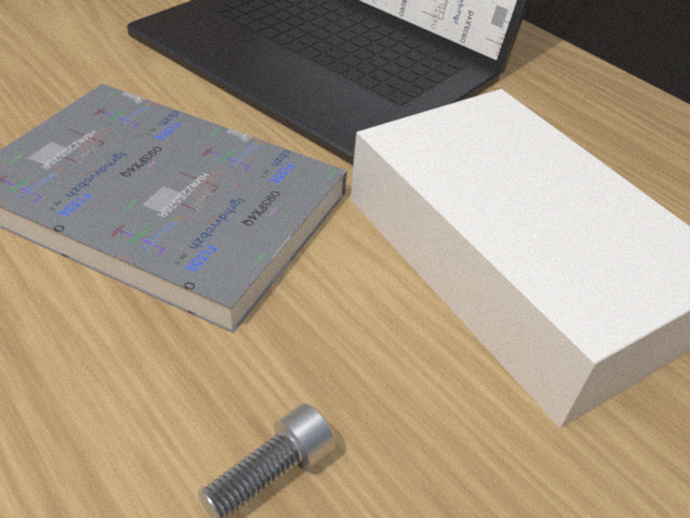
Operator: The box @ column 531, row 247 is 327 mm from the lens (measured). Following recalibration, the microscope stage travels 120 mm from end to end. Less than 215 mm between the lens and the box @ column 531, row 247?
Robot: no
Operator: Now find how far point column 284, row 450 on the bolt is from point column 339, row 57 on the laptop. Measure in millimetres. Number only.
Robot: 349
